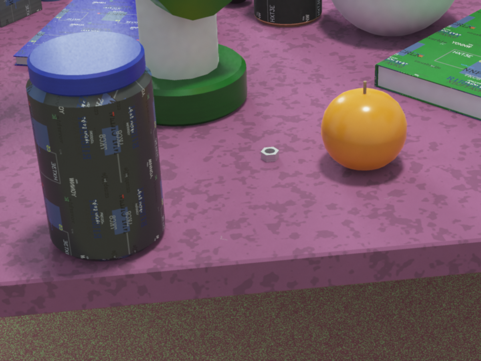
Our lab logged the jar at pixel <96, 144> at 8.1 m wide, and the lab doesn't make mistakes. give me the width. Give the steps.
8.1 m can't be right, so I'll go by the picture.
Depth ≈ 67.1 cm
Edges: (36, 154), (157, 138)
Span in the image = √((157 − 36)² + (154 − 138)²) = 122 px
Focal length ≈ 990 px
Actual span = depth × span in the image / focal length = 67.1 × 122 / 990 = 8.3 cm
